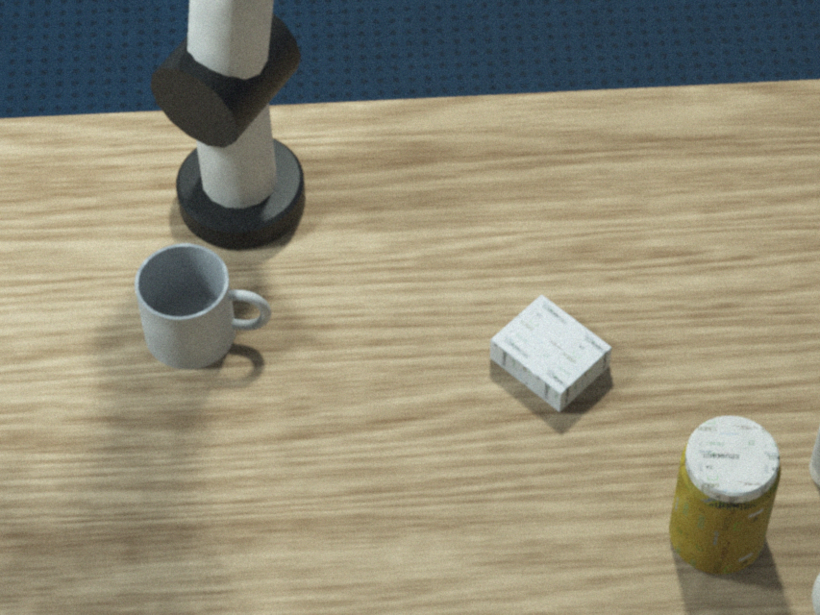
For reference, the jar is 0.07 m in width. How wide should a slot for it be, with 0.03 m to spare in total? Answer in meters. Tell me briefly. That comes to 0.1 m.
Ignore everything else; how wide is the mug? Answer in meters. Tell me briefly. The span of the mug from edge to edge is 0.08 m.
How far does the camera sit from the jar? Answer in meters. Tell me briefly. The distance from the camera to the jar is 1.51 m.
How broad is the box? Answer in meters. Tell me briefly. The physical width of the box comes out to 0.08 m.
